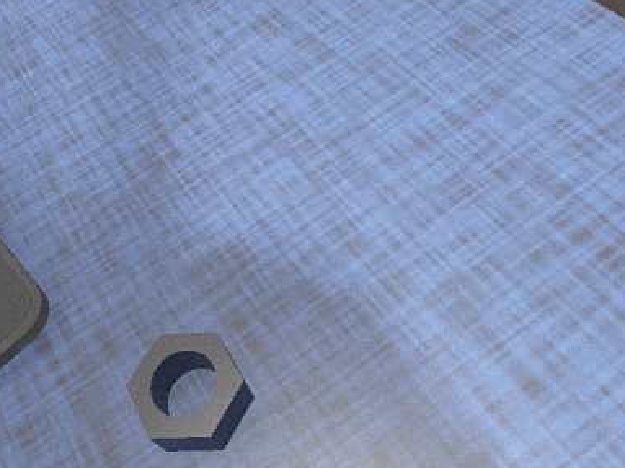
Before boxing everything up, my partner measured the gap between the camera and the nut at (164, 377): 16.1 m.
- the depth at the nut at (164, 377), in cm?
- 16.1 m can't be right. It looks like about 16.1 cm.
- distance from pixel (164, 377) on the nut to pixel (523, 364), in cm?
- 8.8 cm
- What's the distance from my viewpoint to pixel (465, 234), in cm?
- 18.1 cm
